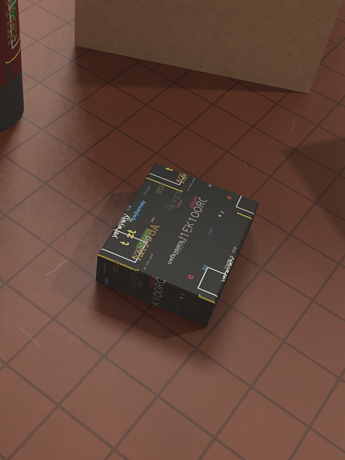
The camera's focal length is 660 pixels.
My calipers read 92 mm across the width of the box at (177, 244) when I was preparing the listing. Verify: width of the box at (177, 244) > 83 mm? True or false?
True
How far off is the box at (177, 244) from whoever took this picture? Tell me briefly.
Depth: 491 mm.
